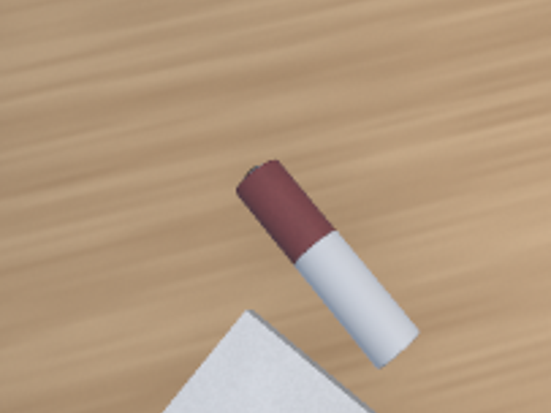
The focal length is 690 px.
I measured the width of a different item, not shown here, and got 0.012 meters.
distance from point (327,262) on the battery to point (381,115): 0.034 meters
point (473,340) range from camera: 0.134 meters
